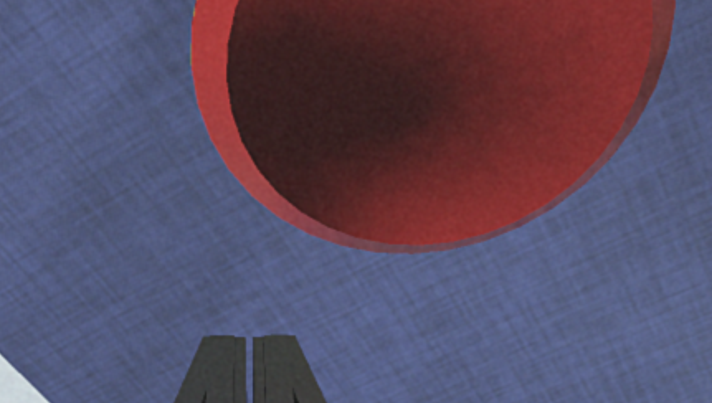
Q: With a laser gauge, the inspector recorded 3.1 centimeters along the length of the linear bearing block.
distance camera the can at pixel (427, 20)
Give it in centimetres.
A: 8.4
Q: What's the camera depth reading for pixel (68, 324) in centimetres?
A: 26.3
